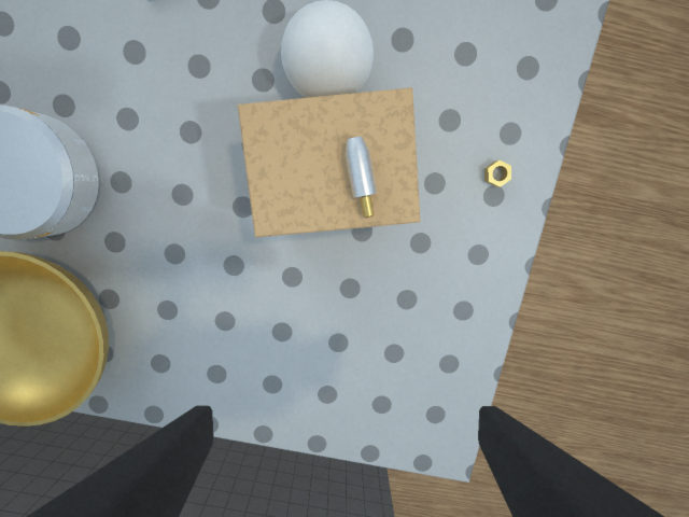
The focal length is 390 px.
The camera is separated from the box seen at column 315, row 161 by 0.195m.
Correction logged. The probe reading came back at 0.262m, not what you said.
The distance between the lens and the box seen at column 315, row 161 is 0.262m.
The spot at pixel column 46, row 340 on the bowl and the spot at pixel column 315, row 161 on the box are 0.353m apart.
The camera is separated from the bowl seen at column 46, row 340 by 0.399m.
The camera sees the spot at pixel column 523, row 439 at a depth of 0.133m.
